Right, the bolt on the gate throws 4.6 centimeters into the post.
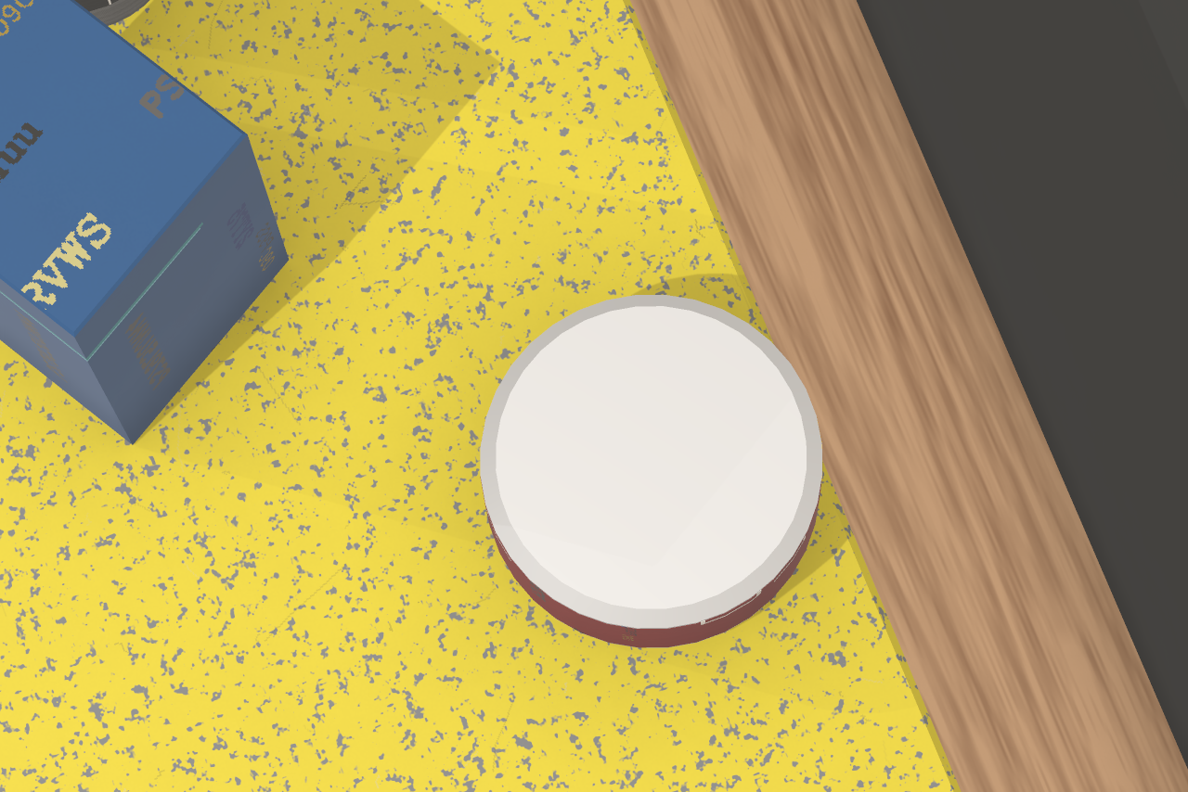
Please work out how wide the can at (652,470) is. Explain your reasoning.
Distance ~ 112.3 cm
Opposite edges: (480, 471), (821, 471)
Apparent size = 821 - 480 = 341 px
Focal length ~ 4540 px
Real size = distance * apparent size / focal length = 112.3 * 341 / 4540 = 8.4 cm
